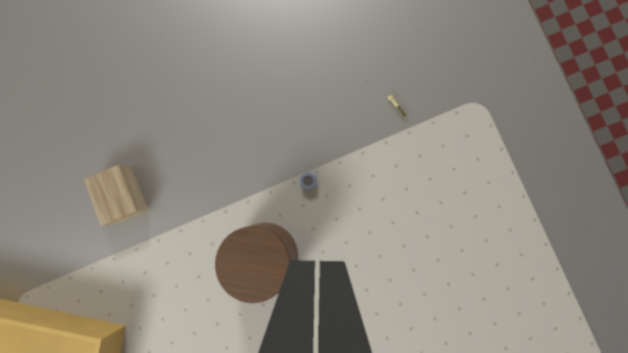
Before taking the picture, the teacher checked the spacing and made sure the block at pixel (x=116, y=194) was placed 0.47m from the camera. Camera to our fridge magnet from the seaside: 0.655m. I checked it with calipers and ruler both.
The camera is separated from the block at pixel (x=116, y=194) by 0.47m.
